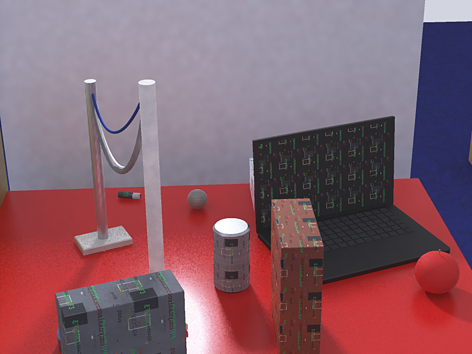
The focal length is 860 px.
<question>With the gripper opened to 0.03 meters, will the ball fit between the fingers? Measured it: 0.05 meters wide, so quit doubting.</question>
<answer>No</answer>
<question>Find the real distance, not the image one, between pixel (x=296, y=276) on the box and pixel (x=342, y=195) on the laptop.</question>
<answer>About 0.61 meters</answer>
